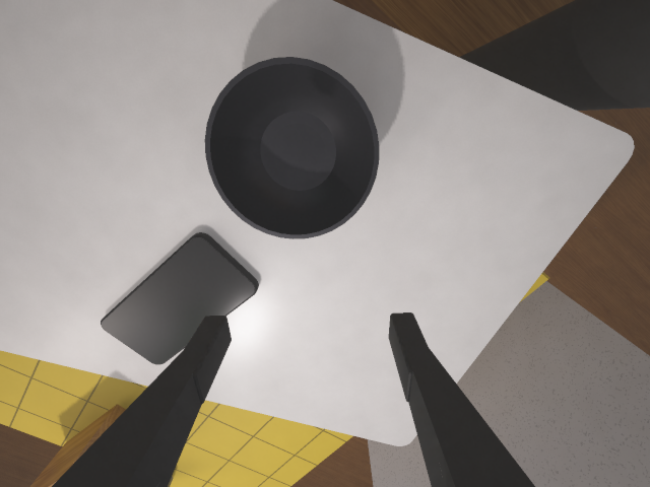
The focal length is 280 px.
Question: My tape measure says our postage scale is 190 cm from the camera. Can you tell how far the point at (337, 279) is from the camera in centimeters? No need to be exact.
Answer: 24 cm.

